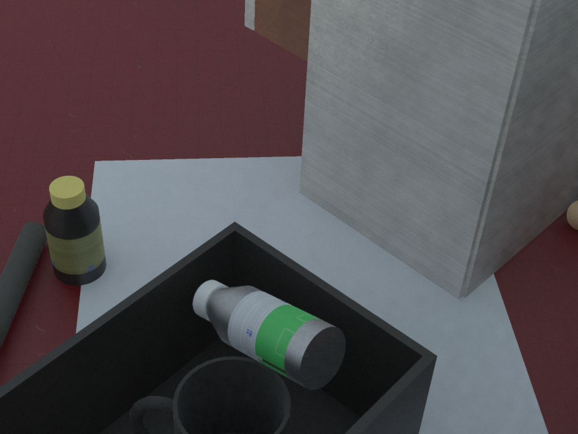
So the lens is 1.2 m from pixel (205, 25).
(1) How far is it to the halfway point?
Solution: 0.6 m.
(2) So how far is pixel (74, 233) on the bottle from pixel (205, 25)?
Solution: 0.481 m.
